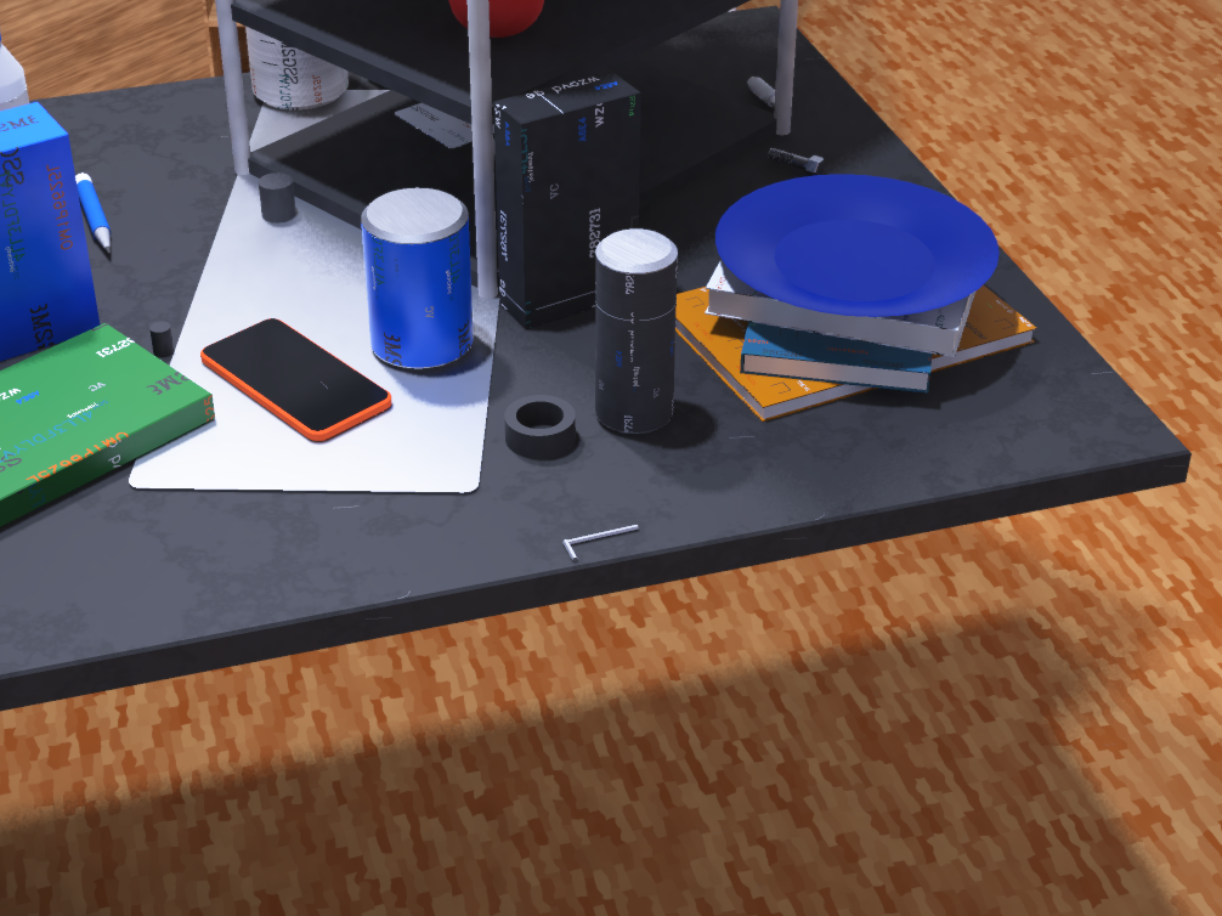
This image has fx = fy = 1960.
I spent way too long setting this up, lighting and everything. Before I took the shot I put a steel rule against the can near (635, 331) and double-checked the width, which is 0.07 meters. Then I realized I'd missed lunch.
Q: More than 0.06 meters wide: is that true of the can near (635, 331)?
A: Yes
